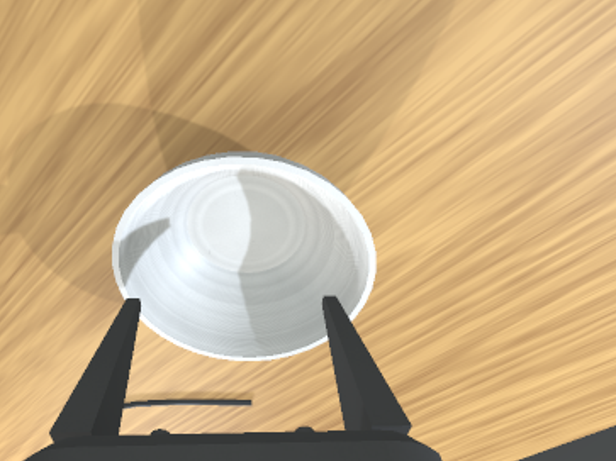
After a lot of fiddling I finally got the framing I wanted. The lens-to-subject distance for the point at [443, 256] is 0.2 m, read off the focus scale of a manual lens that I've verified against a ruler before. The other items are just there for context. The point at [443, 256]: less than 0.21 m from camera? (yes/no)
Yes

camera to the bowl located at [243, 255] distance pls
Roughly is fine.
0.18 m

